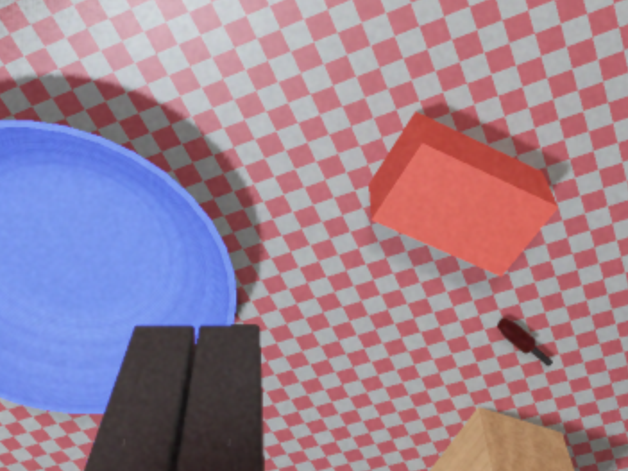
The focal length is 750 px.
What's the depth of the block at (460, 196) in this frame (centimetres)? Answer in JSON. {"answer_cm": 31}
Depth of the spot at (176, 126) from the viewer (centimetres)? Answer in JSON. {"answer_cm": 32}
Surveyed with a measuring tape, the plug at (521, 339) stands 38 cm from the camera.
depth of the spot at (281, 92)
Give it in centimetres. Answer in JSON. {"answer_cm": 31}
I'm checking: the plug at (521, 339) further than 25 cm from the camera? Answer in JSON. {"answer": true}
